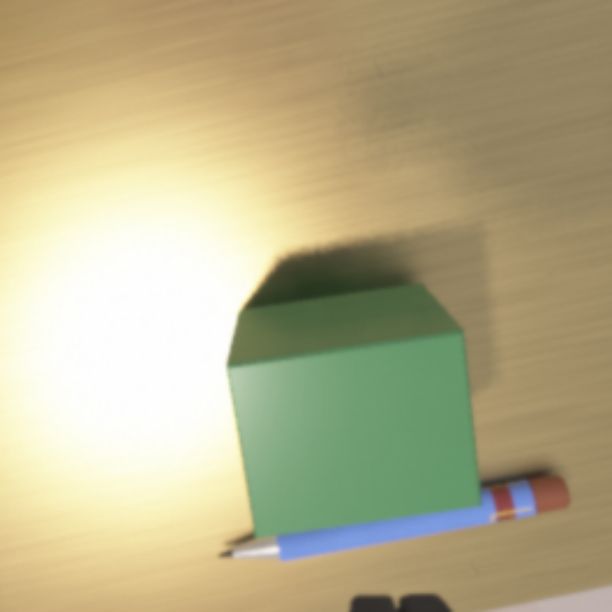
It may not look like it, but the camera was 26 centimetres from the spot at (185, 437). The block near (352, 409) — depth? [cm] About 19.6 centimetres
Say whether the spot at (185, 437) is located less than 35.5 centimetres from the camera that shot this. Yes
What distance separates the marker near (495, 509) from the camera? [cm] About 25.7 centimetres
